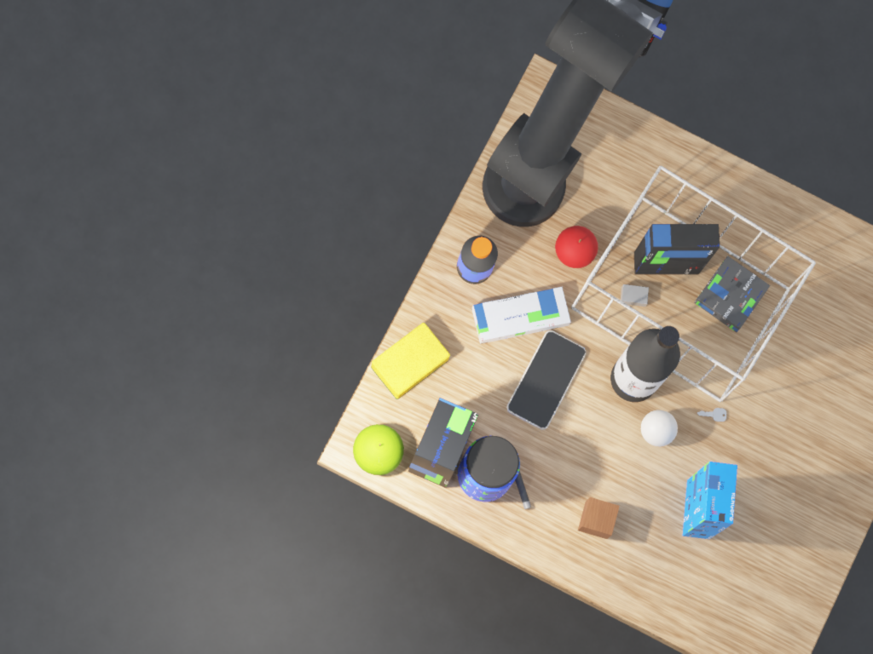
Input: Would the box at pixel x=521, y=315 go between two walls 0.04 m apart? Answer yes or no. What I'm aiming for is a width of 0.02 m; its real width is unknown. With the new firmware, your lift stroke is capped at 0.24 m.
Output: no
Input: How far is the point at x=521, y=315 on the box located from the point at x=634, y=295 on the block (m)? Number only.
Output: 0.19
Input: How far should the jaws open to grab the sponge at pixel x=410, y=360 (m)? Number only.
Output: 0.07
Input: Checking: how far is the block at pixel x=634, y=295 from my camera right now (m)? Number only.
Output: 3.43
